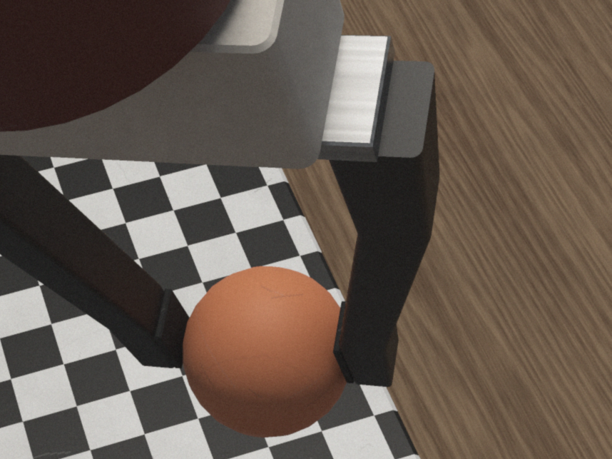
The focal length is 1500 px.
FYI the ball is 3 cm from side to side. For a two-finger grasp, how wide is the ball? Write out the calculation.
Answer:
Actual size = 3.0 cm (your figure)
So the width is 3.0 cm.
